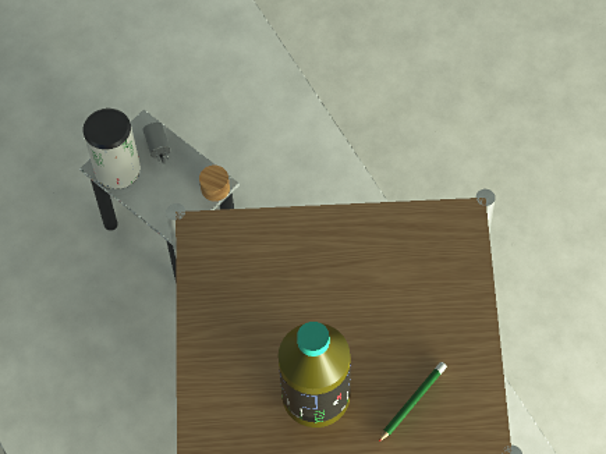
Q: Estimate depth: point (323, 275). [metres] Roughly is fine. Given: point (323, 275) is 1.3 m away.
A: 1.3
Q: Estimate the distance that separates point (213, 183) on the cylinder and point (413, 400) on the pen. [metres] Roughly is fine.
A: 0.6
